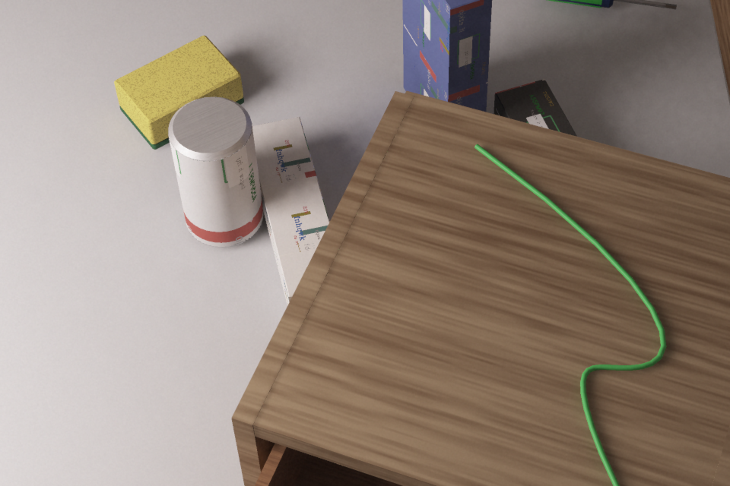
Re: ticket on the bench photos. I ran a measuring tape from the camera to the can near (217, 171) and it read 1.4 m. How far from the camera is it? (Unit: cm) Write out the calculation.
Depth ≈ 140.0 cm (your figure)
Answer: 140.0 cm
